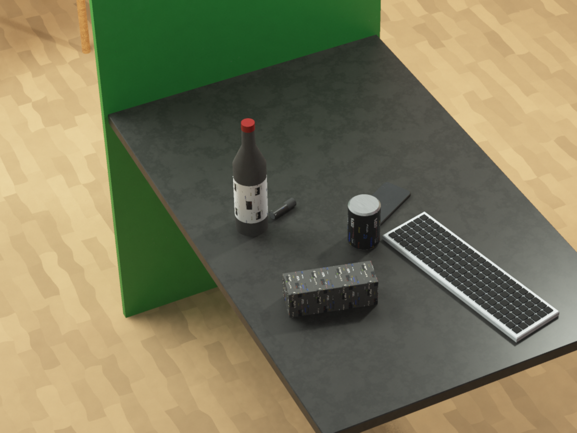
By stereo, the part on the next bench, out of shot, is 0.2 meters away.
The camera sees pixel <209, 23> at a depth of 4.3 meters.
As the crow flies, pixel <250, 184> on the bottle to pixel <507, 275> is 0.6 meters.
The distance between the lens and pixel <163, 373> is 4.6 meters.
